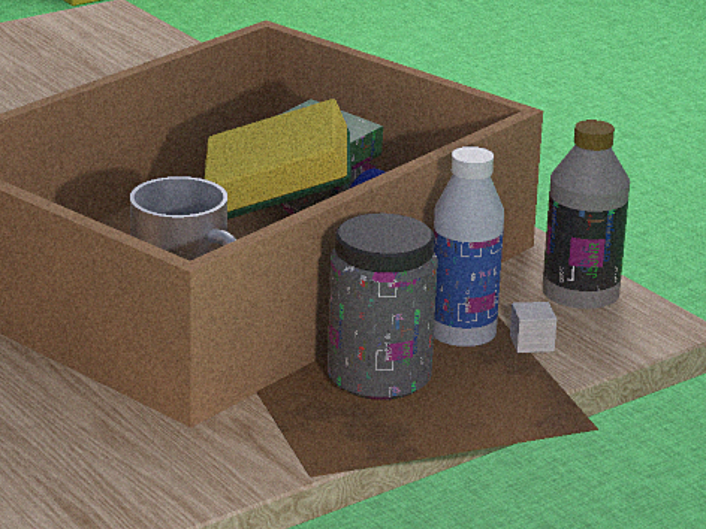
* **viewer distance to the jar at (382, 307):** 1.46 m
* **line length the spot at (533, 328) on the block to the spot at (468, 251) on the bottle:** 0.08 m
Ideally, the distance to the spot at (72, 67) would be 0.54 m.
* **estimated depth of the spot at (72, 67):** 2.07 m
